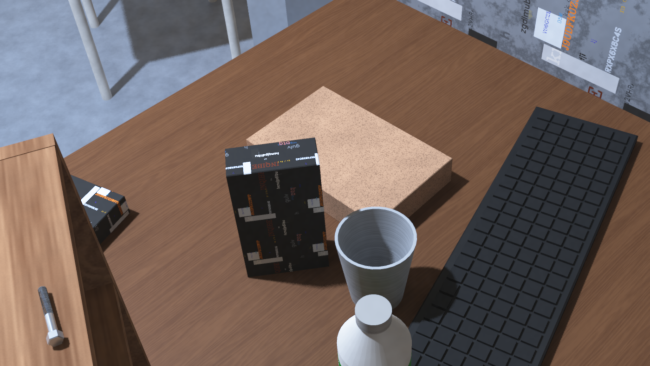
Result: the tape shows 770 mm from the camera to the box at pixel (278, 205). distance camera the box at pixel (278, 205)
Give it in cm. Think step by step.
Depth = 77.0 cm (your figure)
No estimate is needed, so the answer is 77.0 cm.
